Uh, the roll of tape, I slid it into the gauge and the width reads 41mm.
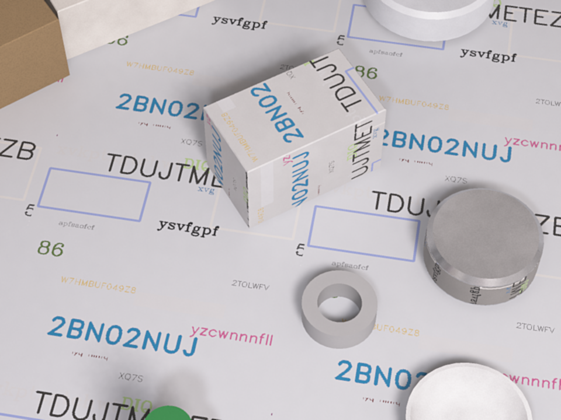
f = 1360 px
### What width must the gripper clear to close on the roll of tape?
41mm

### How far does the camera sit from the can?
Roughly 756mm

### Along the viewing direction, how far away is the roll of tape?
Roughly 761mm

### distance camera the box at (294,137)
Roughly 760mm

